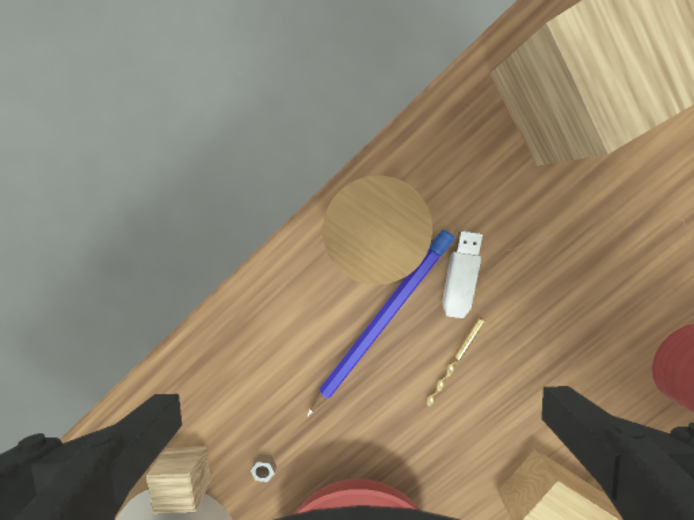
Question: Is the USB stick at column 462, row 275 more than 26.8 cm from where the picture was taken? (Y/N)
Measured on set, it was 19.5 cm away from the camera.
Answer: N

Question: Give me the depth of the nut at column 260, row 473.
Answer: 22.2 cm

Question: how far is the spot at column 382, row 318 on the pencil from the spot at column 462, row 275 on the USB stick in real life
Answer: 5 cm

